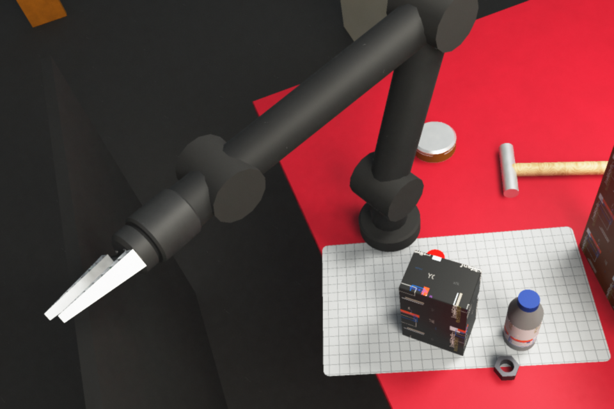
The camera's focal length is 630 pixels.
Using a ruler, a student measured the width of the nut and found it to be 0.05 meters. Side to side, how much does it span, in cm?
5 centimeters.
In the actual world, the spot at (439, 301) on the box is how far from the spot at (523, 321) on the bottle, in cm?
18.3 centimeters.
